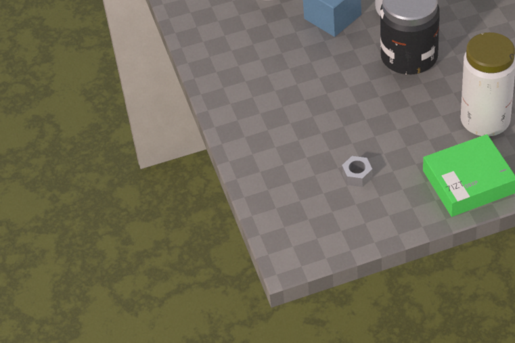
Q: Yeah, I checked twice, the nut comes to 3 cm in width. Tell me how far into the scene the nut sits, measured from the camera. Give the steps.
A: True size: about 3.0 cm (your figure)
Opposite edges: (342, 171), (371, 171)
Size in pixels = 371 - 342 = 29 px
Focal length: about 1340 px
Depth = focal length * true size / size in pixels = 1340 * 3.0 / 29 = 138.6 cm
